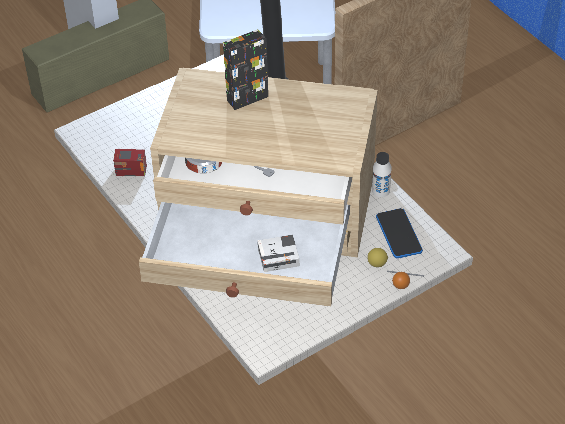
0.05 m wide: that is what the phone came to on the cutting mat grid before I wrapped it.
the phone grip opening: 0.05 m
